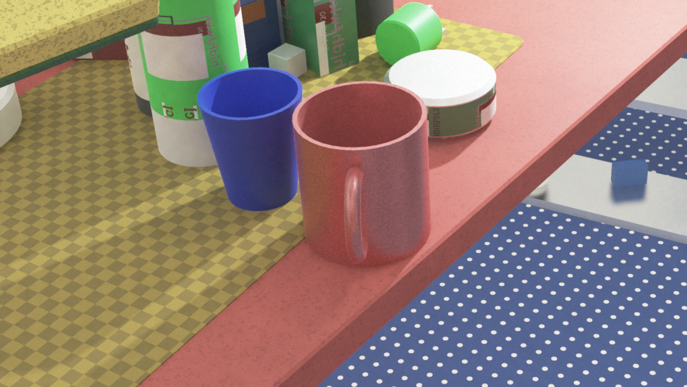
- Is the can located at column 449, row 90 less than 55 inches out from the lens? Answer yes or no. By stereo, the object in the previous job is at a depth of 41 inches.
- Yes.
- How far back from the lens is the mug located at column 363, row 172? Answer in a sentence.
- The z-distance from the camera to the mug located at column 363, row 172 is 29 inches.
